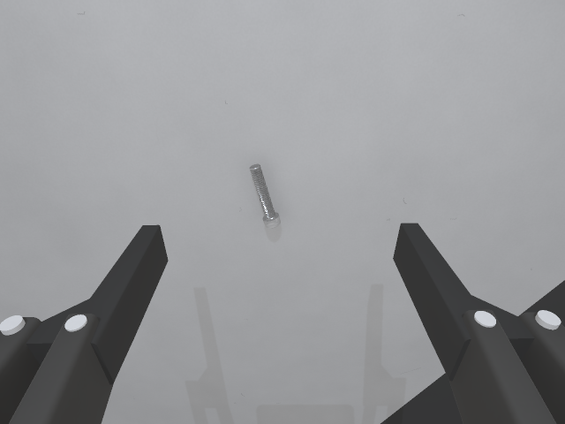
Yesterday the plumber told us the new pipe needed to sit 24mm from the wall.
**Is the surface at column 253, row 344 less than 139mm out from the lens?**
No

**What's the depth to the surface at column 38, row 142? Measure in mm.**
140

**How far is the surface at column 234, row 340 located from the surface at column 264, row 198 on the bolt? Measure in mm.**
102

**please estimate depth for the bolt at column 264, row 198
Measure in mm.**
146

